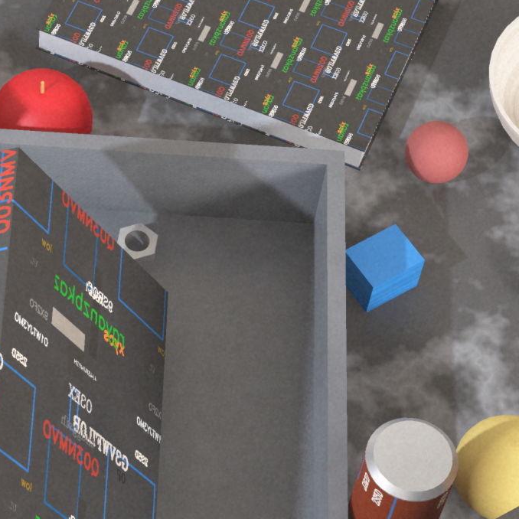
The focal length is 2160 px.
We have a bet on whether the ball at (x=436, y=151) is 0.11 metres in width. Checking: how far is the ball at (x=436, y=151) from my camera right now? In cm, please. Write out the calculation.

True span ≈ 4.2 cm
Edge pixels: (405, 152), (468, 152)
Span in the image = 468 − 405 = 63 px
Distance = focal length × true span ÷ span in the image = 2160 × 4.2 ÷ 63 = 144.0 cm
